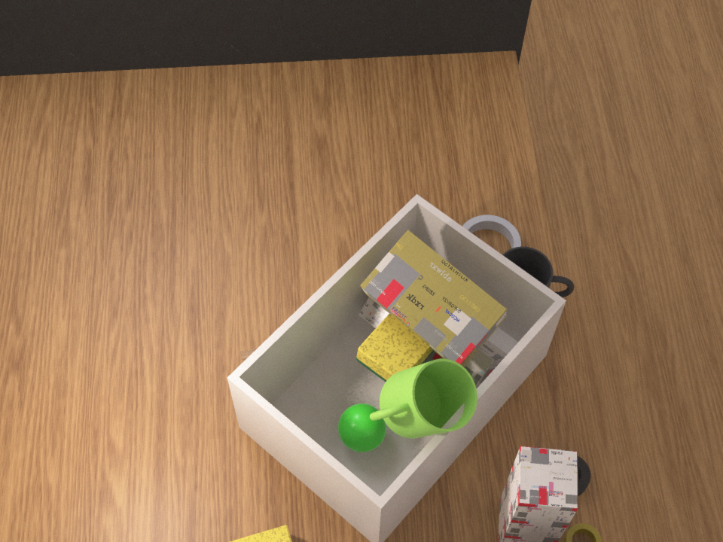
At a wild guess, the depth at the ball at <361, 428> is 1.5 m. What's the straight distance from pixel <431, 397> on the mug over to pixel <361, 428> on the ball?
About 0.11 m, straight-line.
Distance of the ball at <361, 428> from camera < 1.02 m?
No
